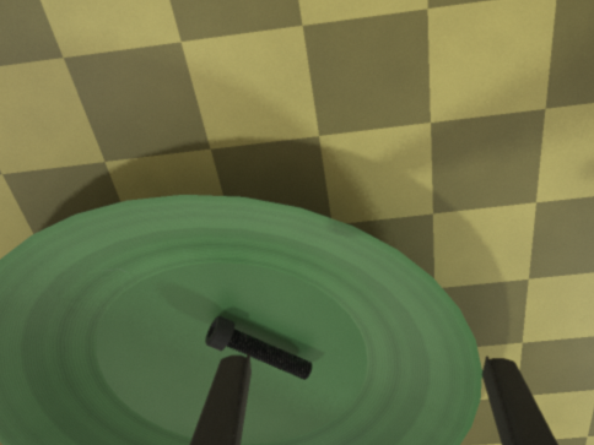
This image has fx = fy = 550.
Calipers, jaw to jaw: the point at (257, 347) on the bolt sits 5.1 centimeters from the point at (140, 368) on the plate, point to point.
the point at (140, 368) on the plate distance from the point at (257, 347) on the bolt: 5.1 centimeters
